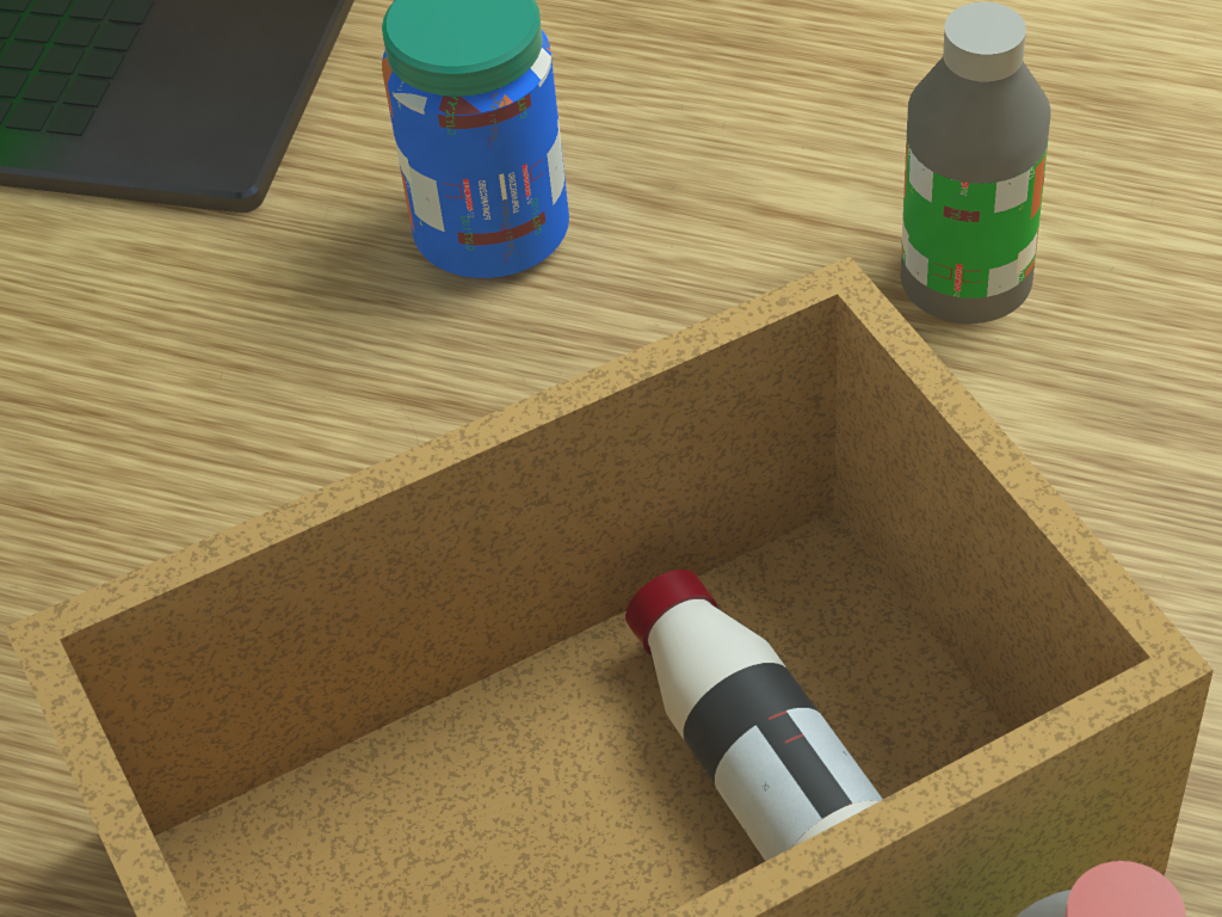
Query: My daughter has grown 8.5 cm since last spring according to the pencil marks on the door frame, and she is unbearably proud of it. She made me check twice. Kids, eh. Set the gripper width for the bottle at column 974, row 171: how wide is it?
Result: About 5.3 cm
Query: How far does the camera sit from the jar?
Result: About 87.1 cm
